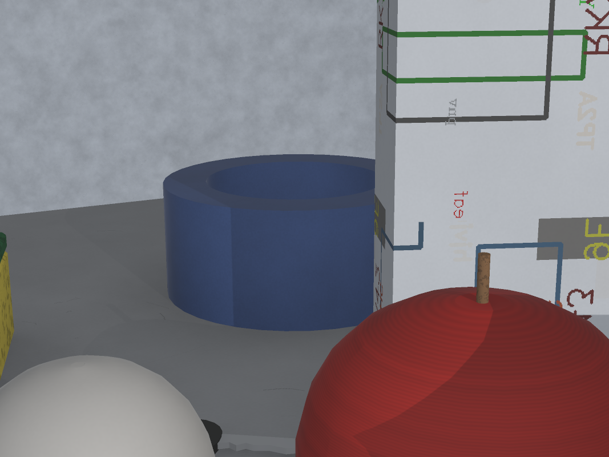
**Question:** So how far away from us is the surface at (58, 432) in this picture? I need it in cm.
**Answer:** 19.8

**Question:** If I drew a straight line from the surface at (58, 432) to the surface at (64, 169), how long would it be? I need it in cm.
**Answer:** 272.3

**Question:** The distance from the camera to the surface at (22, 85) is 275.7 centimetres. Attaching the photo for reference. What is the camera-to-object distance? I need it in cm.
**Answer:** 275.7

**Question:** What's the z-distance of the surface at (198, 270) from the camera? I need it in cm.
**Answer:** 40.2

